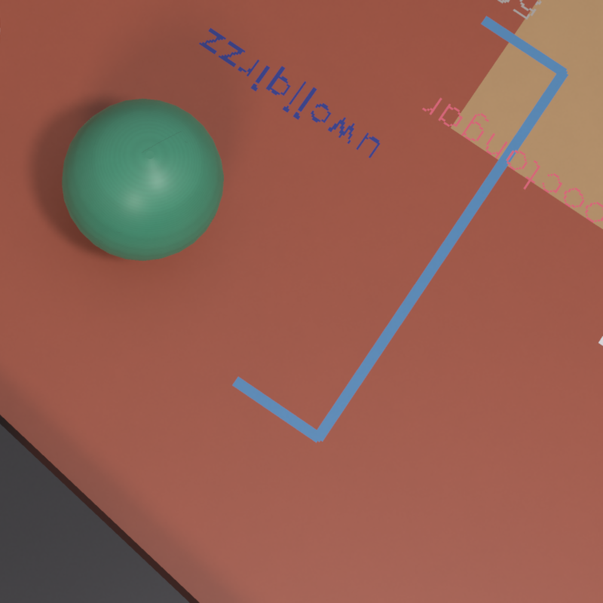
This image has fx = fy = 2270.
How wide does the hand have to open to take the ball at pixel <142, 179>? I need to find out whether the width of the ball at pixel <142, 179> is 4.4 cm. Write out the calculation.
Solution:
Depth ≈ 55.0 cm
Endpoints: (85, 236), (199, 123)
Size in the image = √((199 − 85)² + (236 − 123)²) = 161 px
True size = depth × size in the image / focal length = 55.0 × 161 / 2270 = 3.9 cm
